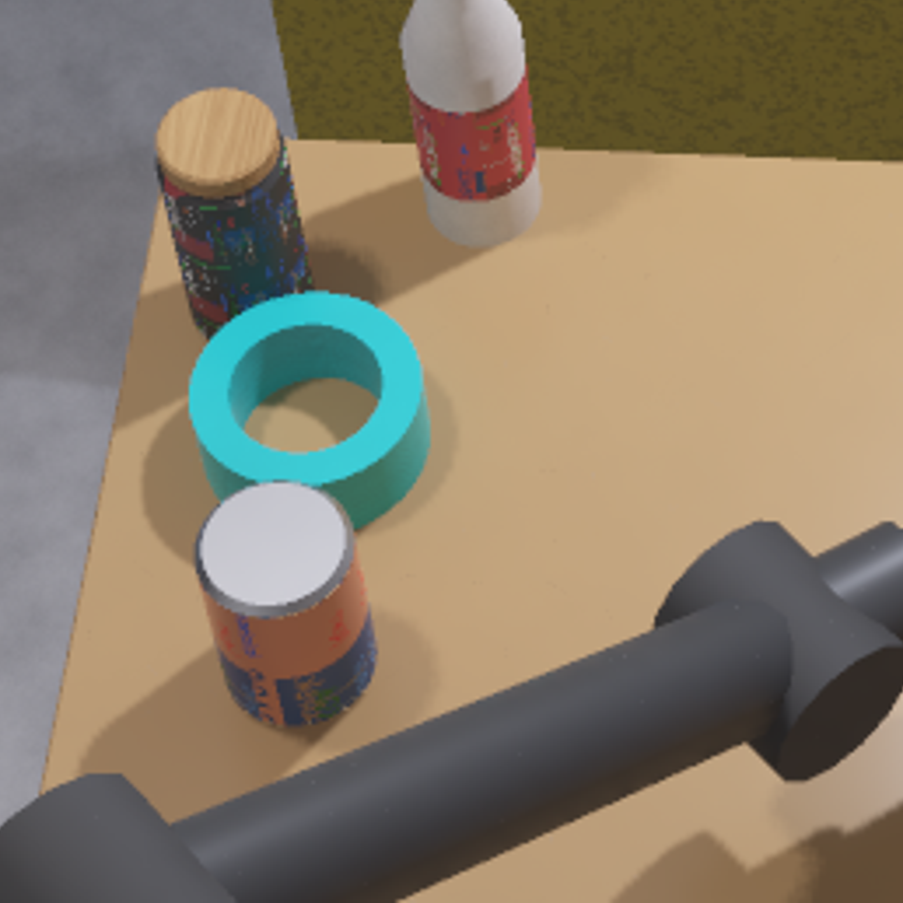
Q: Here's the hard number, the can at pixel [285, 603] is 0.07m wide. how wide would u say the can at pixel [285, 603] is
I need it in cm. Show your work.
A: Physical size ≈ 7.0 cm, as given
There's nothing to calculate: the width is 7.0 cm.
